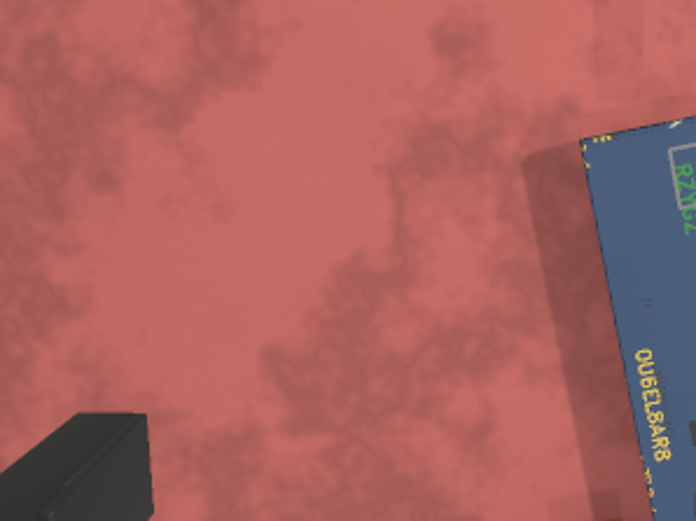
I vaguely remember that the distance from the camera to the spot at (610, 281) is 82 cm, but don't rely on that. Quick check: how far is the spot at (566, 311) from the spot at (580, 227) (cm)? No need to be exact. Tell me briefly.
Around 2 cm, point to point.
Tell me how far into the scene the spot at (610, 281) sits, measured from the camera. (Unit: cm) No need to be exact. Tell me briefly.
Close to 20 cm.
